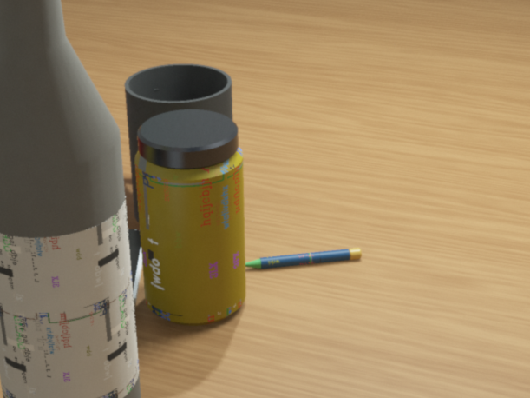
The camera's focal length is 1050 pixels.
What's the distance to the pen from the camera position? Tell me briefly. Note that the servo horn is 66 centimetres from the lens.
The range from the camera to the pen is 76.3 centimetres.

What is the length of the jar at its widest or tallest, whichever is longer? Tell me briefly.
The span of the jar along its longest direction is 14.2 centimetres.

